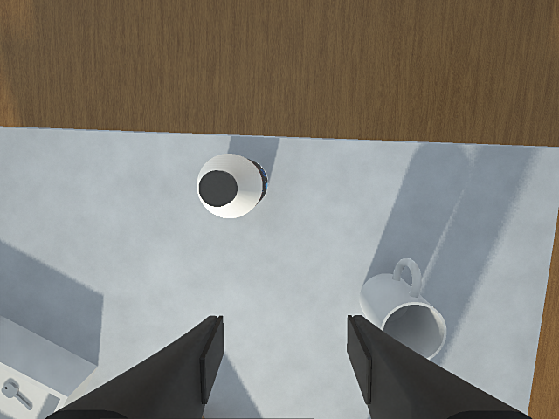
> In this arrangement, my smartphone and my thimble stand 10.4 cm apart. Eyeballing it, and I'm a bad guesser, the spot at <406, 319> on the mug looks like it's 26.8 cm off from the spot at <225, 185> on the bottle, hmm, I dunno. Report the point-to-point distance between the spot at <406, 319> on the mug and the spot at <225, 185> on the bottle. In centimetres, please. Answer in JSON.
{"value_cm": 32.8}
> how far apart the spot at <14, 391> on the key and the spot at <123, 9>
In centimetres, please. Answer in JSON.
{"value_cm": 132.3}
